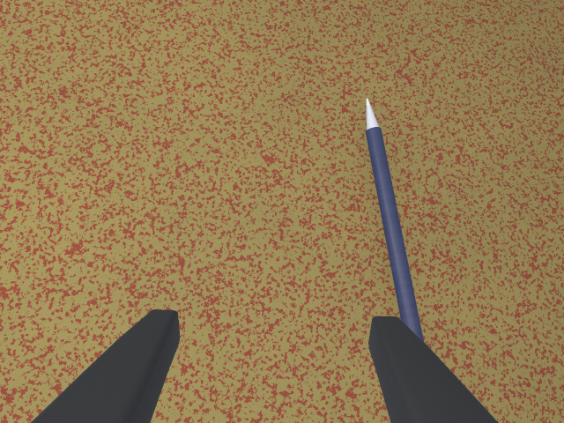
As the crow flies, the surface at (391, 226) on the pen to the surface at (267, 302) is 6.7 cm.
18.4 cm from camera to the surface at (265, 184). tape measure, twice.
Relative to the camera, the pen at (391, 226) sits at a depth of 17.9 cm.
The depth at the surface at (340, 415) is 16 cm.
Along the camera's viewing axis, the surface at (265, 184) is 18.4 cm out.
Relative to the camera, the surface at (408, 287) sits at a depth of 17.2 cm.
